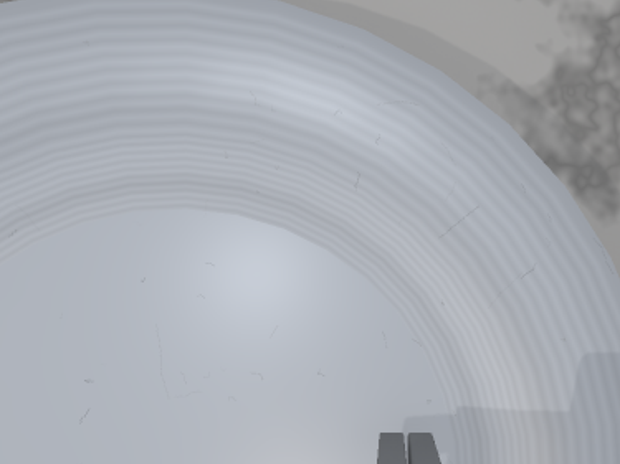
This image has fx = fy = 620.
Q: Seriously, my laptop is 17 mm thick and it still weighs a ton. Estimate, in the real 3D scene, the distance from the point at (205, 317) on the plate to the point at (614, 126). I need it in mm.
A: approximately 129 mm
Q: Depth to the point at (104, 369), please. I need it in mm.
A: approximately 163 mm
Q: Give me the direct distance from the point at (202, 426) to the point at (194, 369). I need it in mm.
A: approximately 15 mm
